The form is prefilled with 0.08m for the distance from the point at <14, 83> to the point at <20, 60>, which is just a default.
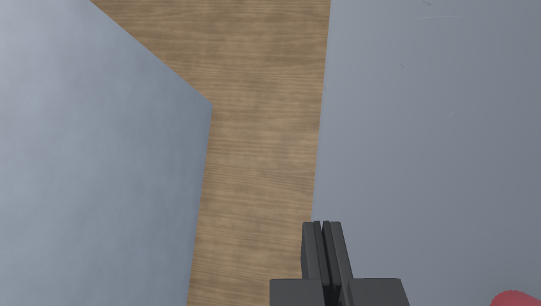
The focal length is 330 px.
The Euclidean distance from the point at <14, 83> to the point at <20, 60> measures 0.03m.
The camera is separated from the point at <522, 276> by 0.18m.
